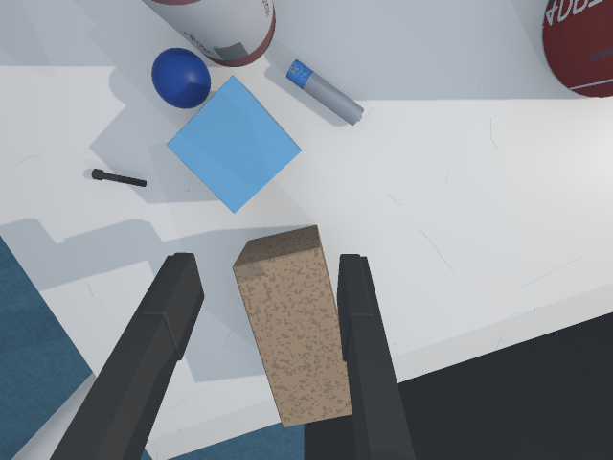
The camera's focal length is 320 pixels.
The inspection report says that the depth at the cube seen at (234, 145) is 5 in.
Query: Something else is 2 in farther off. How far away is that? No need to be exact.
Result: That would be 7 in.
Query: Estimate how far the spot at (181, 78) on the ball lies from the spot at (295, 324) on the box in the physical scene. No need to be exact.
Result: A straight line from the spot at (295, 324) on the box to the spot at (181, 78) on the ball would be 5 in long.
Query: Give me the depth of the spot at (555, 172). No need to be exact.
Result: The spot at (555, 172) has a depth from the camera of 7 in.
